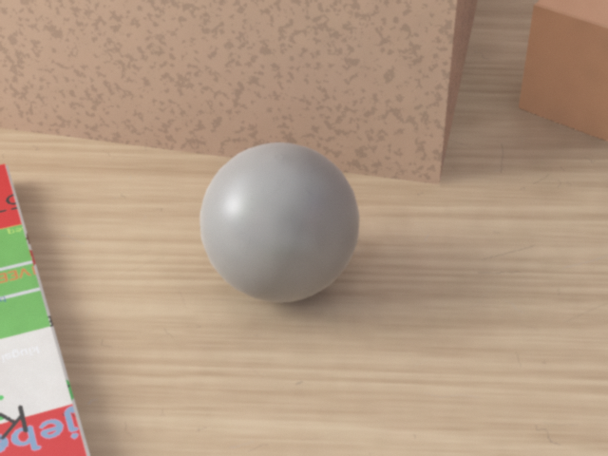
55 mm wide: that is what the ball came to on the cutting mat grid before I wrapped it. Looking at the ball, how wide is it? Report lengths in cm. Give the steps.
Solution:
True size ≈ 5.5 cm (given)
Answer: 5.5 cm
